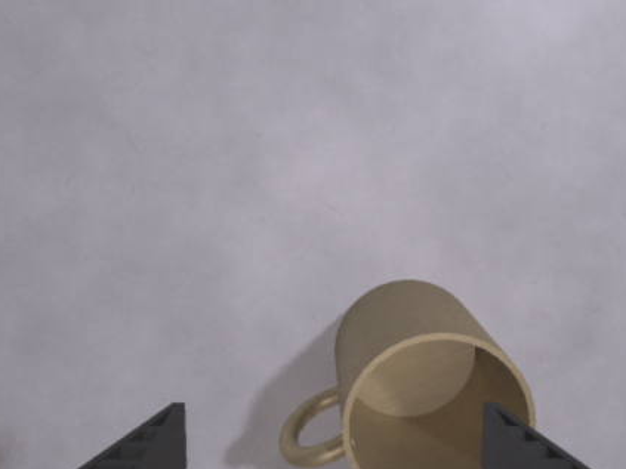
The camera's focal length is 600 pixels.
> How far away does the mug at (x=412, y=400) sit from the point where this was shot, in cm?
36.7 cm
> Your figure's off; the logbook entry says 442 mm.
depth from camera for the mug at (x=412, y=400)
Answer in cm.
44.2 cm
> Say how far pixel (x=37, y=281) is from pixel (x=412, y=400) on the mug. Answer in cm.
28 cm
